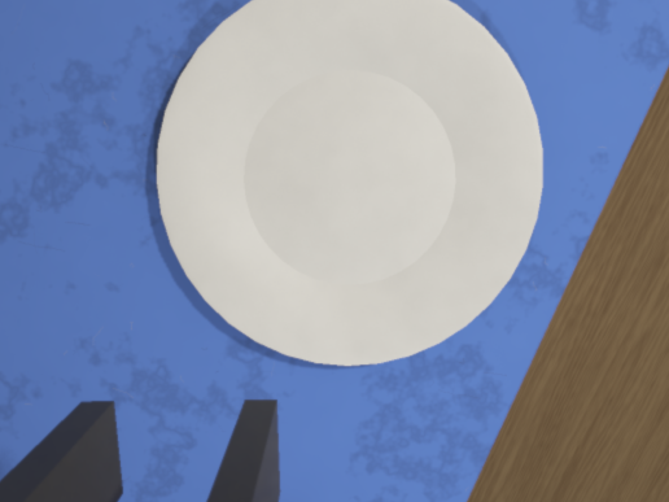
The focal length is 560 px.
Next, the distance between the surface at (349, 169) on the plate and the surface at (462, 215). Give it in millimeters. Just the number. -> 72
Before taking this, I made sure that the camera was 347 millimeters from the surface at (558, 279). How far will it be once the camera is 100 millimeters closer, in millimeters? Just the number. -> 247
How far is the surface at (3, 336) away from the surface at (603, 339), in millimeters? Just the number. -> 1317
